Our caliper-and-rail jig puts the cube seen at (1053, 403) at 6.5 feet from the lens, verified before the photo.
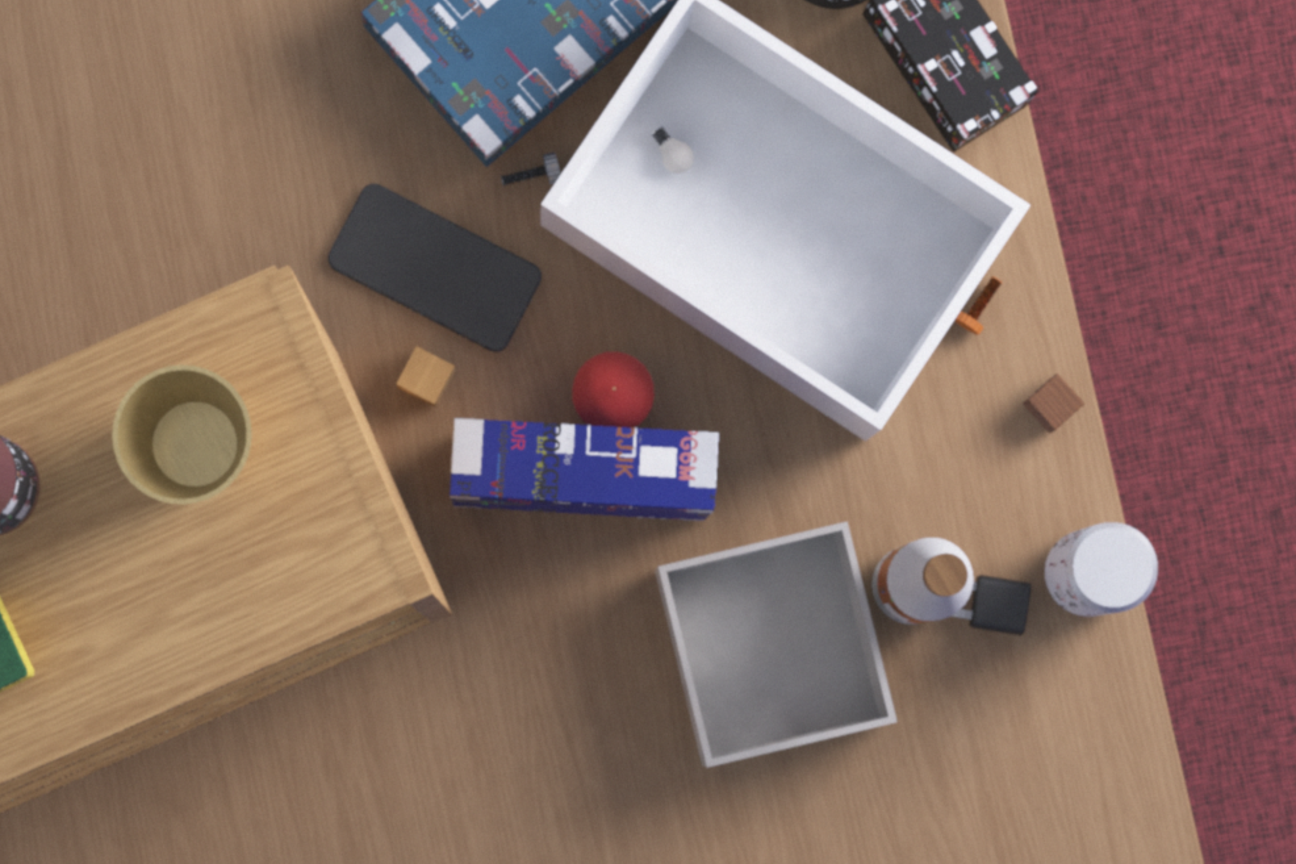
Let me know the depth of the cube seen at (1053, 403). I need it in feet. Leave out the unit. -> 6.5
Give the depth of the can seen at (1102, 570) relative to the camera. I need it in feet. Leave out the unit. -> 6.3
